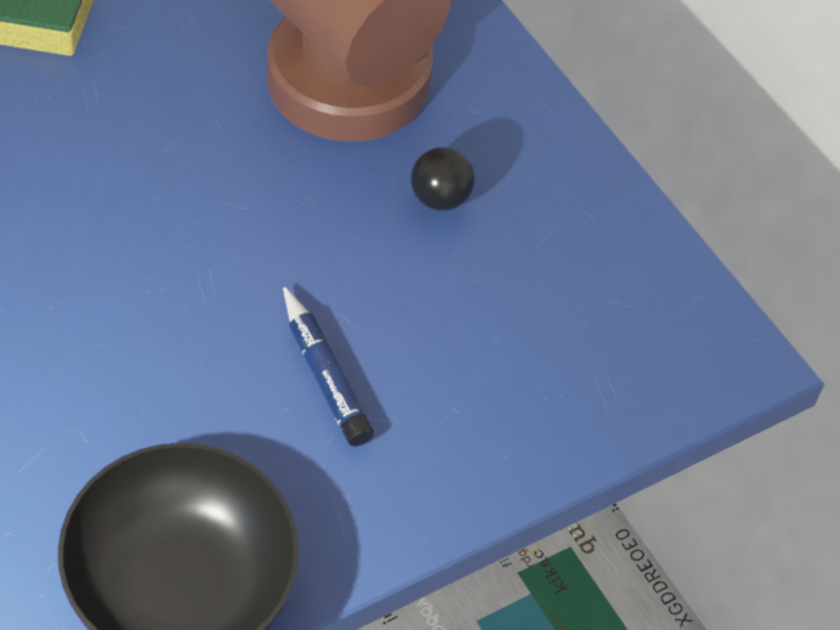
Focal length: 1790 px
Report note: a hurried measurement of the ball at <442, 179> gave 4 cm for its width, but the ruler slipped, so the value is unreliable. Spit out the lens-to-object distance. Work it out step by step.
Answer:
True size: about 4.1 cm
Edges: (420, 200), (464, 157)
Size in the image = sqrt((464 - 420)^2 + (200 - 157)^2) = 62 px
Depth = focal length * true size / size in the image = 1790 * 4.1 / 62 = 118.4 cm
